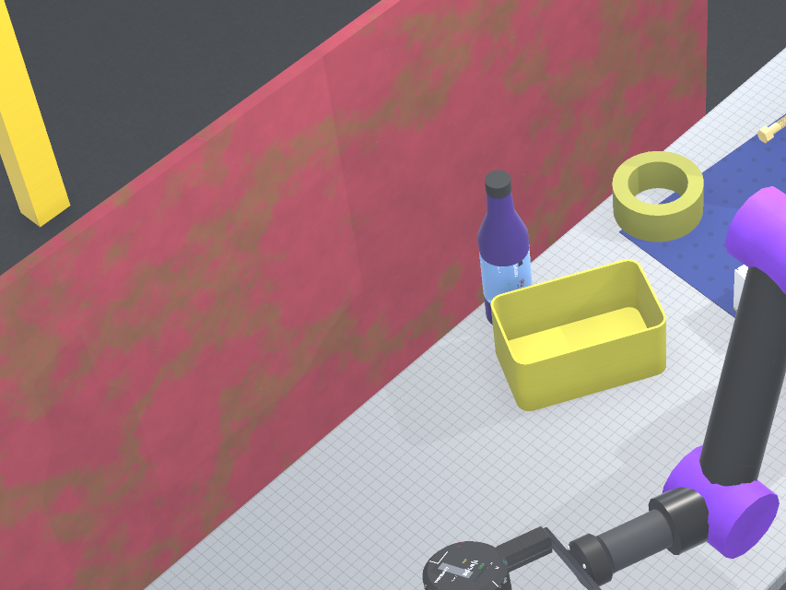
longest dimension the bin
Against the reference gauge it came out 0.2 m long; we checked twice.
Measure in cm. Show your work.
Physical size = 20.0 cm (your figure)
So the length is 20.0 cm.
